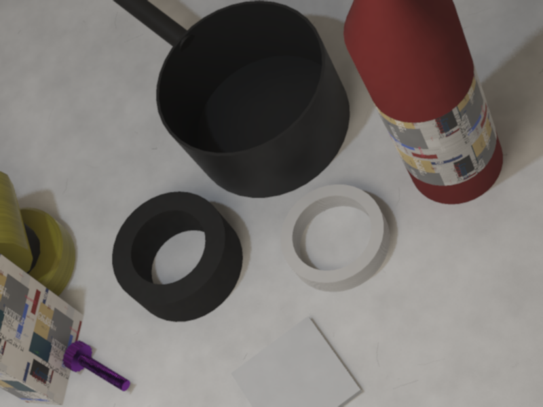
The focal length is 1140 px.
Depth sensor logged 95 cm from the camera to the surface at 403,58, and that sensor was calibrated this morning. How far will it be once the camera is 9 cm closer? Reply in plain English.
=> Going by the figure you gave, it's 86 cm.
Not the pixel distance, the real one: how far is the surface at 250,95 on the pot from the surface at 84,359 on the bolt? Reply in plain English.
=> In the real scene, the surface at 250,95 on the pot and the surface at 84,359 on the bolt are separated by 35.4 cm, point to point.
